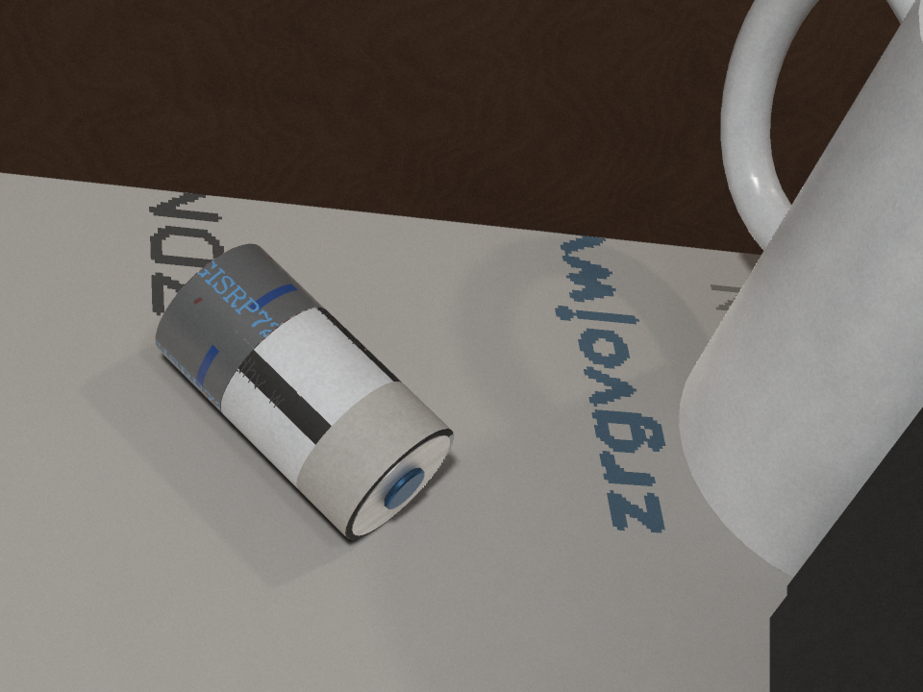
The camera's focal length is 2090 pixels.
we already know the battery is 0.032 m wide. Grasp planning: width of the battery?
0.032 m

